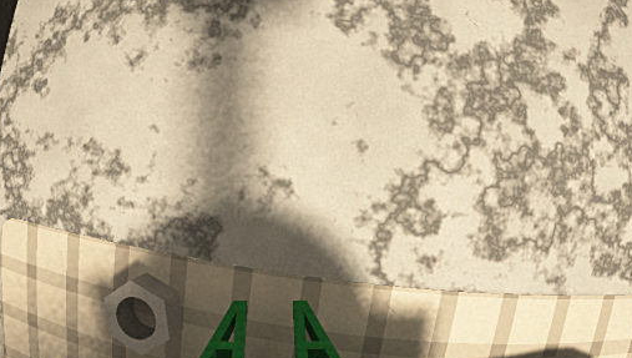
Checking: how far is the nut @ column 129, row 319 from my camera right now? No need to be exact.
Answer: 0.14 m.
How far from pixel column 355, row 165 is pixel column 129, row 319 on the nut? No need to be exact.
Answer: 0.1 m.
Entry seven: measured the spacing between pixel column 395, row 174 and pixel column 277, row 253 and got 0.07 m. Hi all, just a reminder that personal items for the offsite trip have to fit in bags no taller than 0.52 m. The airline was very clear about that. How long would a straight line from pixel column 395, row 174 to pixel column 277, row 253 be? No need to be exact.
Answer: 0.07 m.
